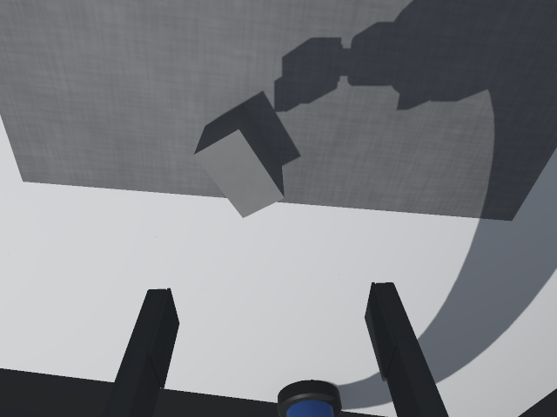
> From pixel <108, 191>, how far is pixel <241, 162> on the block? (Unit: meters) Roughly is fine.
It comes to 0.14 m.
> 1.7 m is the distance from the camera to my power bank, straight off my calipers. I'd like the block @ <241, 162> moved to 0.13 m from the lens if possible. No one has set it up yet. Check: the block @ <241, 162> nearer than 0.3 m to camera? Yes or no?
yes
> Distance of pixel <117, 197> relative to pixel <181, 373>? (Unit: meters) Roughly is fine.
They're about 0.28 m apart.
